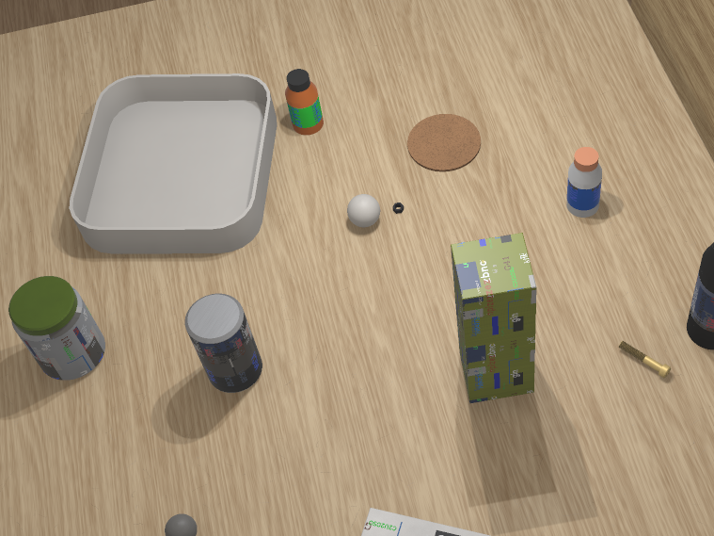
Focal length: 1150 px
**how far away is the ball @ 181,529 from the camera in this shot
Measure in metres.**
1.23 meters.

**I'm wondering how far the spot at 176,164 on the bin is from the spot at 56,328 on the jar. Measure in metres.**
0.35 meters.

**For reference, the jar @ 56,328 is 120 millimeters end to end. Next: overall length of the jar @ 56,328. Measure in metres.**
0.12 meters.

